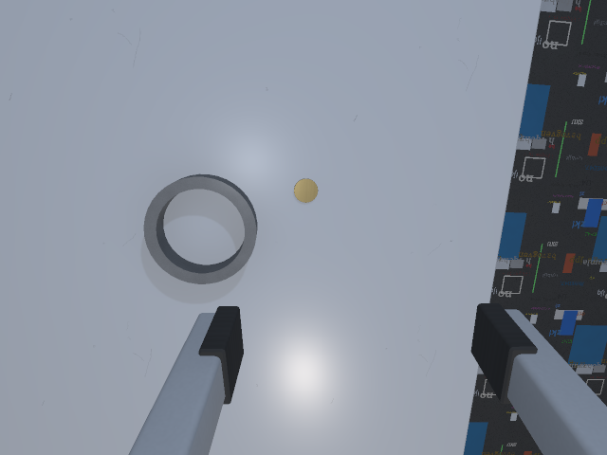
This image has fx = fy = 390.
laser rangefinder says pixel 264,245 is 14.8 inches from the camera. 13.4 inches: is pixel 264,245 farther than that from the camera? Yes
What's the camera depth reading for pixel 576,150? 46.7 inches
